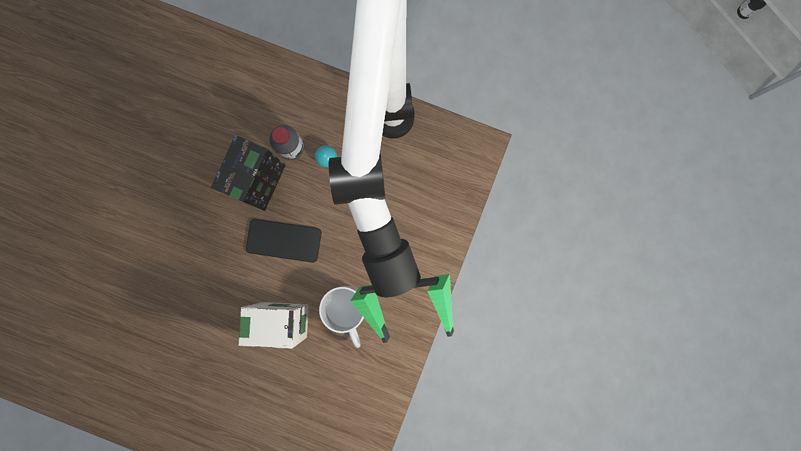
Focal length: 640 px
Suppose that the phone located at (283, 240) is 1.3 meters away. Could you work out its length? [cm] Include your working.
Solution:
Distance ≈ 130.0 cm (from the question)
Edges: (247, 235), (319, 246)
Size in the image = √((319 − 247)² + (246 − 235)²) = 73 px
Physical size = distance × size in the image / focal length = 130.0 × 73 / 640 = 14.8 cm
